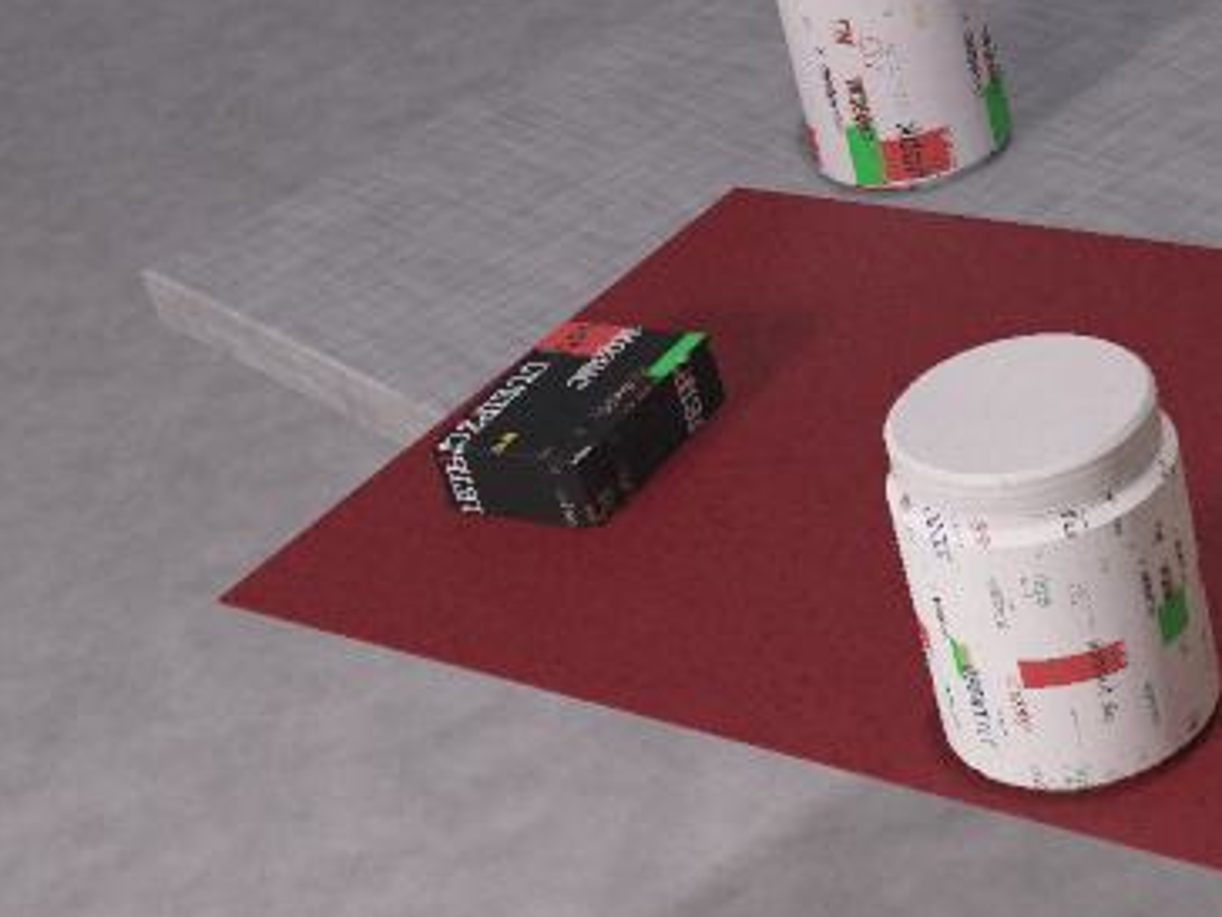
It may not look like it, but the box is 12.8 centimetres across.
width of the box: 12.8 centimetres
